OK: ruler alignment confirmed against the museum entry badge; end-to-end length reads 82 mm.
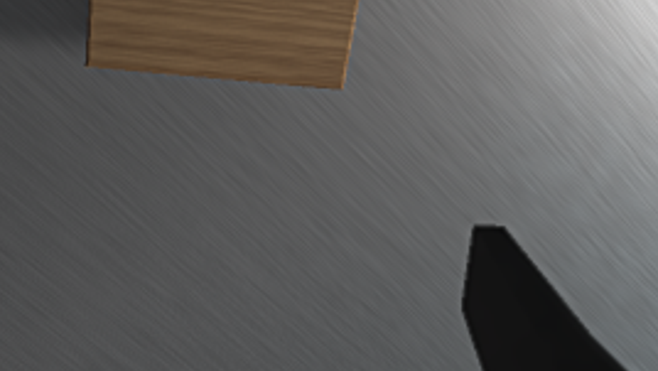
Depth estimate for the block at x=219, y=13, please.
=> 257 mm
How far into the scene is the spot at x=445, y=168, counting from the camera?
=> 326 mm
